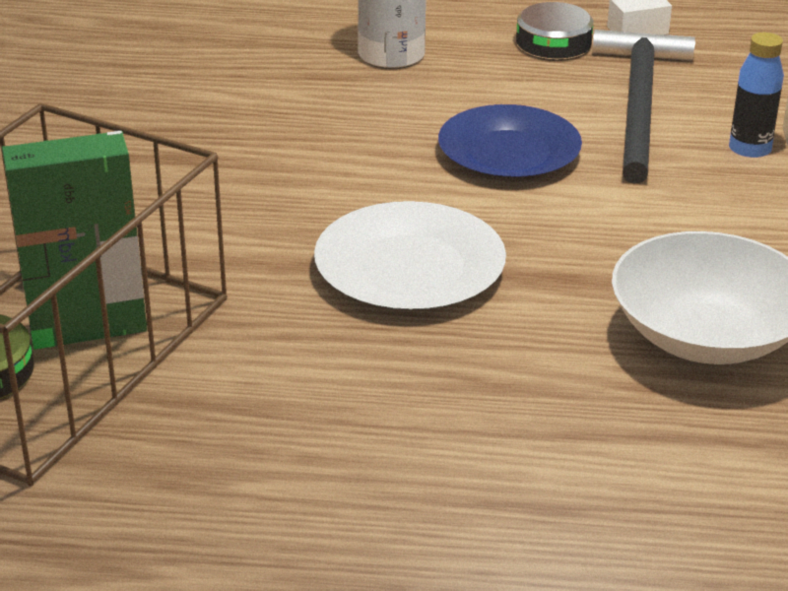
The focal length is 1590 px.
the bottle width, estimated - 0.04 m
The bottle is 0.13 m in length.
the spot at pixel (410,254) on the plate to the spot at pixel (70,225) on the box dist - 0.33 m
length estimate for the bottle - 0.13 m
